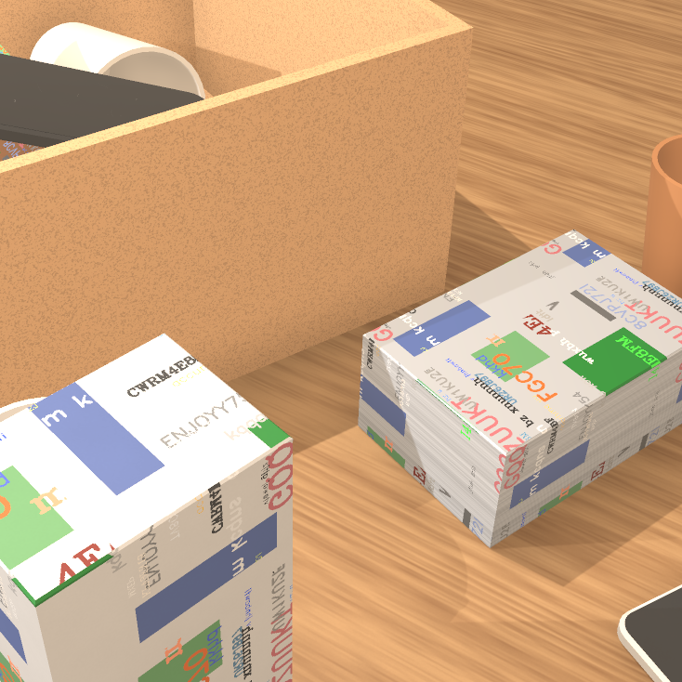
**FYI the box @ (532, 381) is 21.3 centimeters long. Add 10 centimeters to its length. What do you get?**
31.3 centimeters

